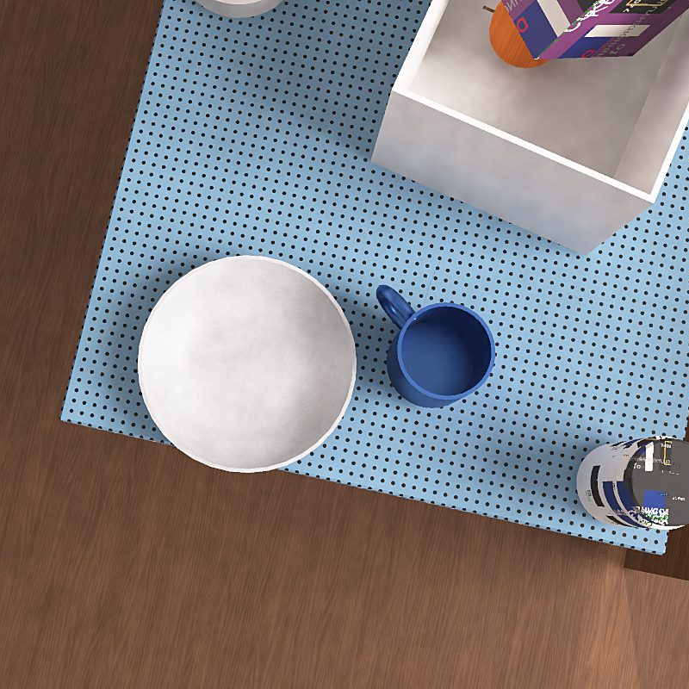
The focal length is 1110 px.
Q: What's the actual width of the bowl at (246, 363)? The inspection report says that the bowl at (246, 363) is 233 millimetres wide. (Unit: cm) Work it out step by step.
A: Real size ≈ 23.3 cm (given)
Answer: 23.3 cm
